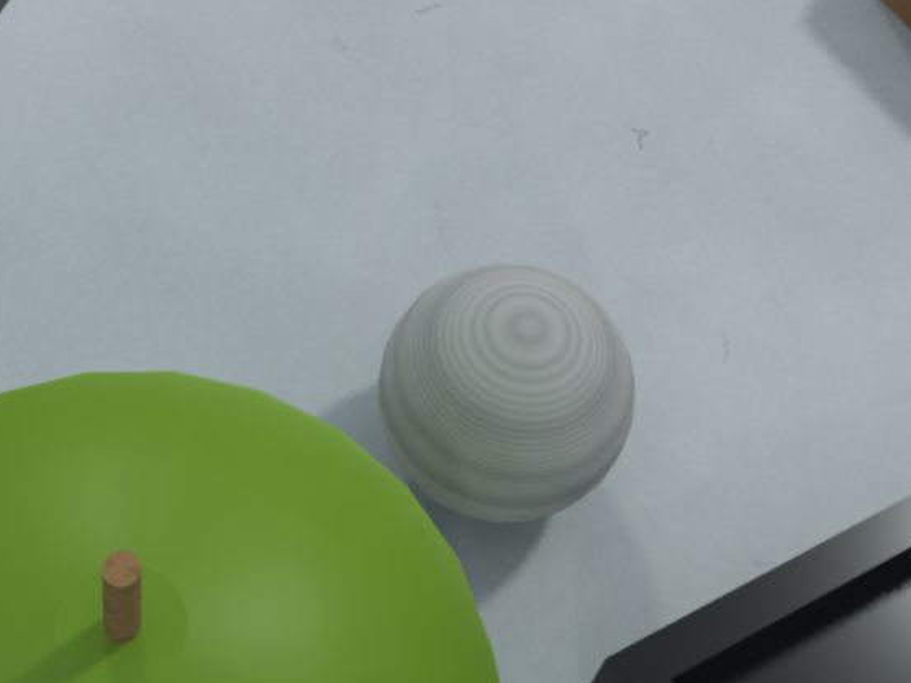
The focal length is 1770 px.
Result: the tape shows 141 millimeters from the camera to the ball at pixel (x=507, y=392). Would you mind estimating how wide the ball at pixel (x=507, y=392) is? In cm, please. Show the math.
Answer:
Depth ≈ 14.1 cm, as given
Opposite edges: (377, 392), (633, 392)
Span in pixels = 633 − 377 = 256 px
True span = depth × span in pixels ÷ focal length = 14.1 × 256 ÷ 1770 = 2.0 cm
